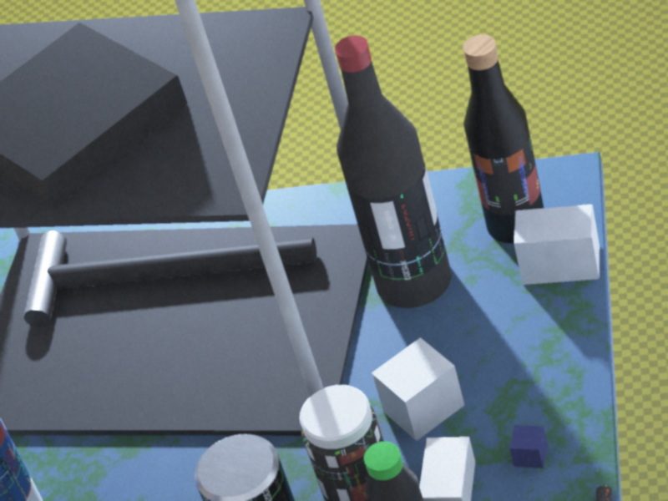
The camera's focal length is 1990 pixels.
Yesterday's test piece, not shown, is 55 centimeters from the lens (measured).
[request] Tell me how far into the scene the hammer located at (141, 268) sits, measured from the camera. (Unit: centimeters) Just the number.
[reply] 200
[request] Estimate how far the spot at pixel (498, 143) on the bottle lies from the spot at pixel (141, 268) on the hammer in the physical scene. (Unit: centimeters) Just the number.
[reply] 39
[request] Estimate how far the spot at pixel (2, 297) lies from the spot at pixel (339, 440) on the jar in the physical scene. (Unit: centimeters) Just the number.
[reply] 53
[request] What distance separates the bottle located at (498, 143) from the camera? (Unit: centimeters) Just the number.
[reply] 187
